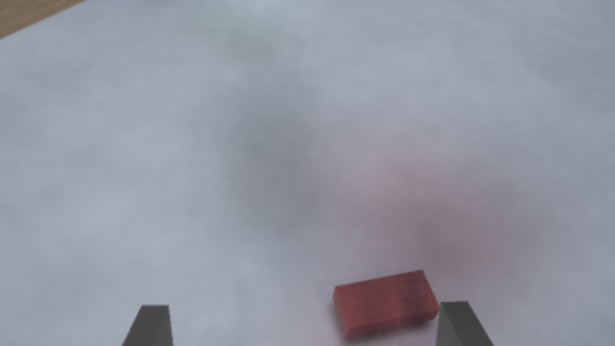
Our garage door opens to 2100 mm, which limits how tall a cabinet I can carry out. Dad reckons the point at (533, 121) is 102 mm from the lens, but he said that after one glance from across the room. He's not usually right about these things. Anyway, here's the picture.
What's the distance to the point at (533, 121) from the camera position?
463 mm

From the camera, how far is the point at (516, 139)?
444 mm

